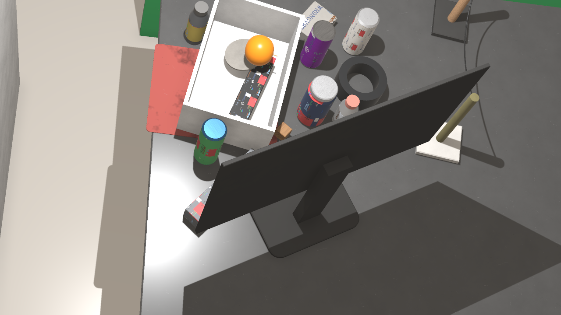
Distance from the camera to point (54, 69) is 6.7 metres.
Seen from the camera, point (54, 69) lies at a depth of 6.7 metres.
